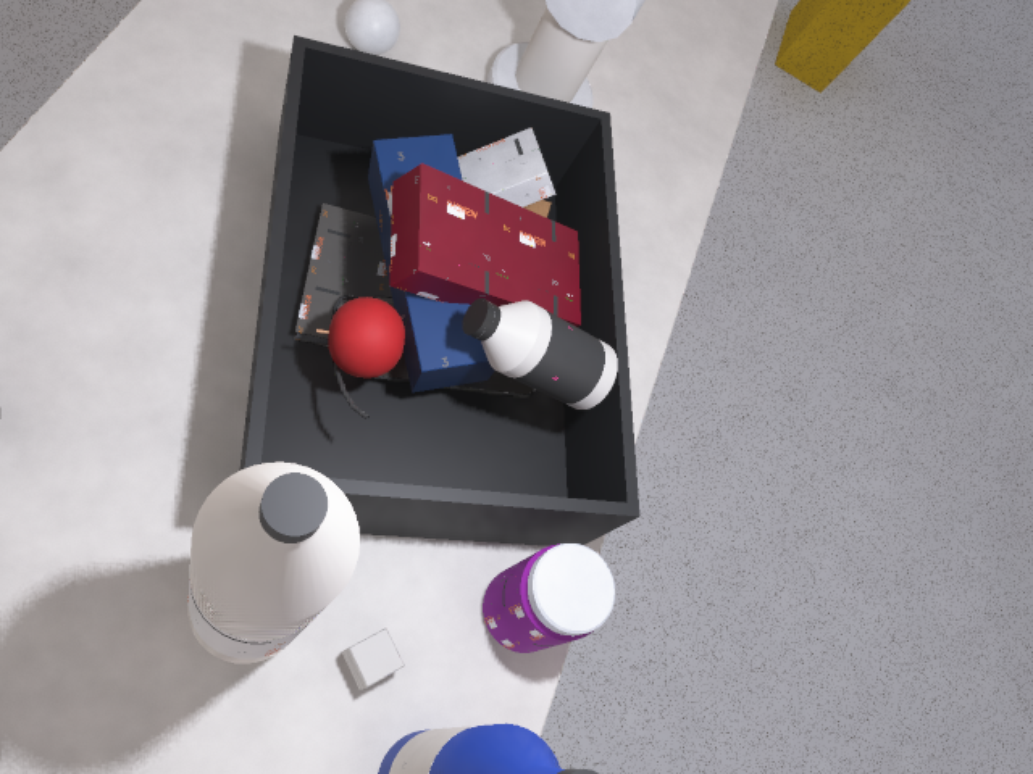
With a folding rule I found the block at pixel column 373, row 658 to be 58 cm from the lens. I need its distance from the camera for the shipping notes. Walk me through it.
Depth ≈ 58.0 cm, as given
No estimate is needed, so the answer is 58.0 cm.
